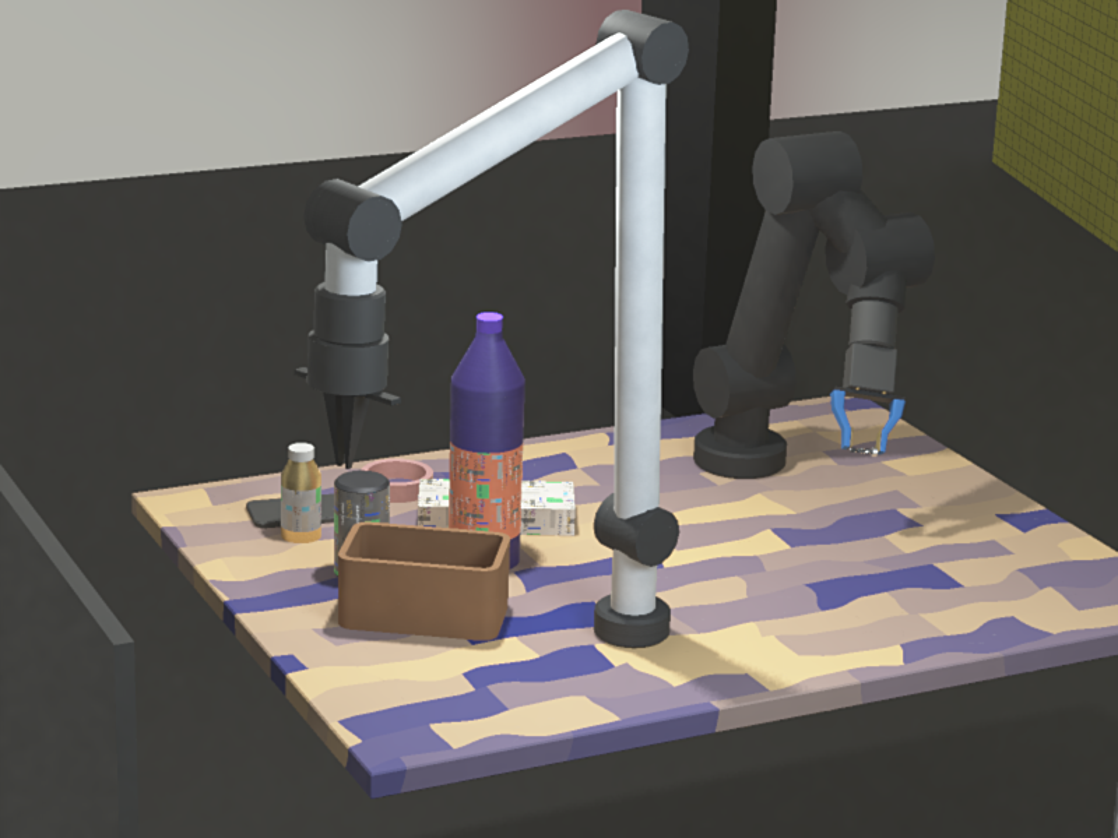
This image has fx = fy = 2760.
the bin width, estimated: 0.19 meters
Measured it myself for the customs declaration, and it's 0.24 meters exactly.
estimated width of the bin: 0.24 meters
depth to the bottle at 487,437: 4.03 meters
